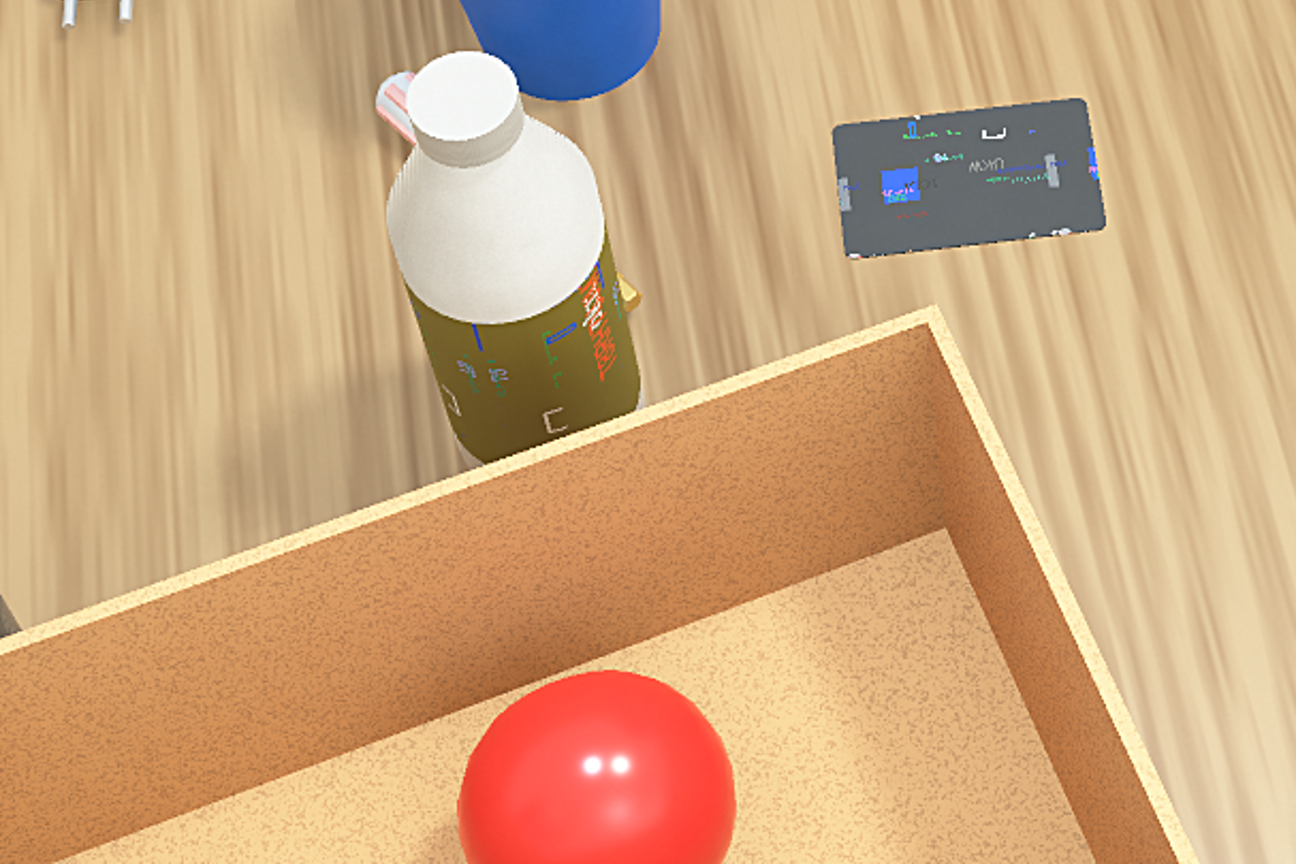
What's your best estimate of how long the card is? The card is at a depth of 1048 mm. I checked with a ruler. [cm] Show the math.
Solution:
Depth: about 104.8 cm (your figure)
Edge pixels: (839, 192), (1096, 163)
Apparent size = sqrt((1096 - 839)^2 + (192 - 163)^2) = 259 px
Focal length: about 3170 px
Real size = depth * apparent size / focal length = 104.8 * 259 / 3170 = 8.6 cm
